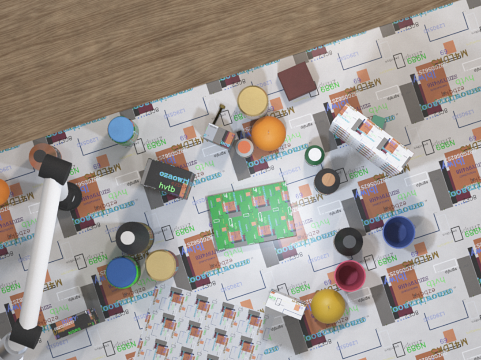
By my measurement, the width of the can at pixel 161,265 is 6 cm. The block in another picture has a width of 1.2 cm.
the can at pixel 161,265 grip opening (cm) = 6
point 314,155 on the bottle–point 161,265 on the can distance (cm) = 34
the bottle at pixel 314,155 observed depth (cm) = 303
